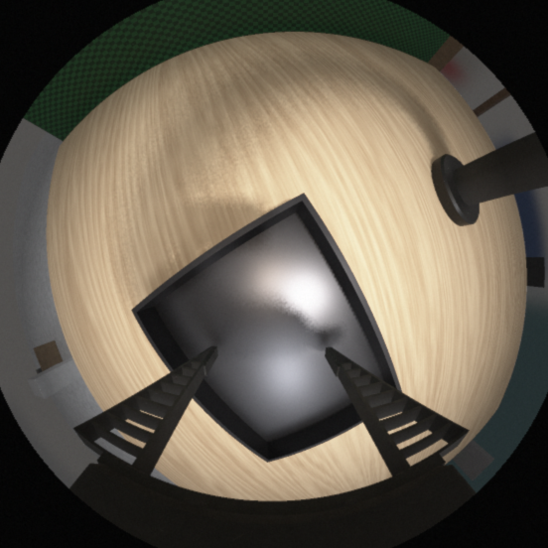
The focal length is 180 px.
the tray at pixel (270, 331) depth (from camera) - 13.3 cm.
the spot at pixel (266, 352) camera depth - 13.3 cm.
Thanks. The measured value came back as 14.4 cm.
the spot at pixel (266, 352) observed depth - 14.4 cm.
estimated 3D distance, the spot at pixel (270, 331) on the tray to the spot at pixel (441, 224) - 22.3 cm.
